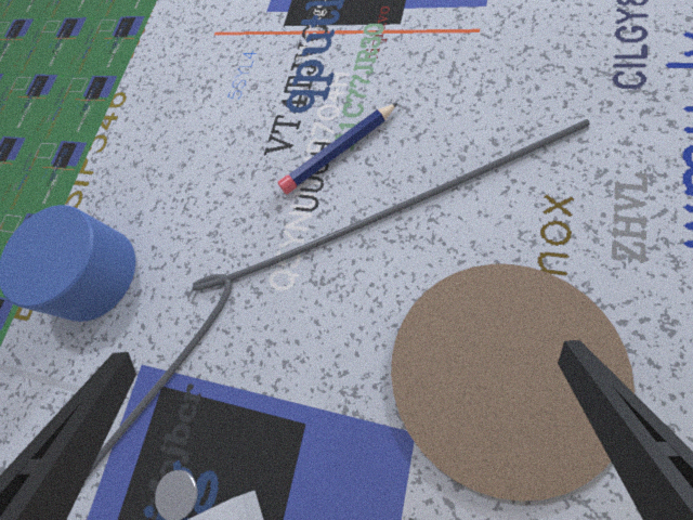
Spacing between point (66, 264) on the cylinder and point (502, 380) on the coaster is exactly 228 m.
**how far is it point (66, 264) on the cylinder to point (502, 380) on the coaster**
That 228 m doesn't fit this picture. I'd estimate 228 mm.

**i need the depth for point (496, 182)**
233 mm.

